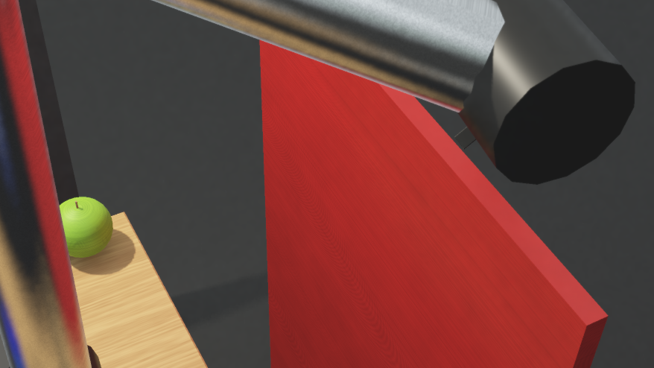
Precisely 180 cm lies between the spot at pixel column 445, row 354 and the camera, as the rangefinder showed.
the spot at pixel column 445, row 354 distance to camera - 180 cm.
